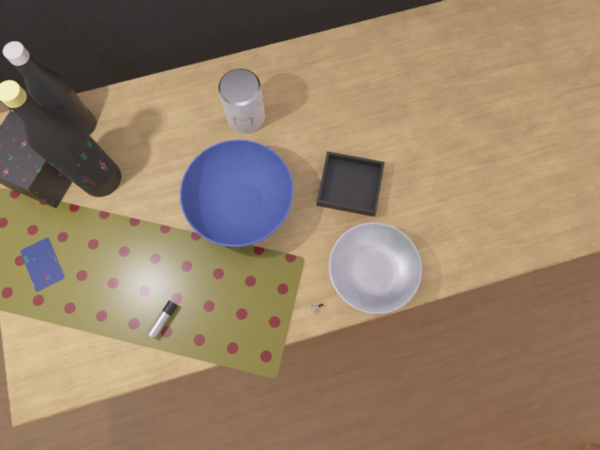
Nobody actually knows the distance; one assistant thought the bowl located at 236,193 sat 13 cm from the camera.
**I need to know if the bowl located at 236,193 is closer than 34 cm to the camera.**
no

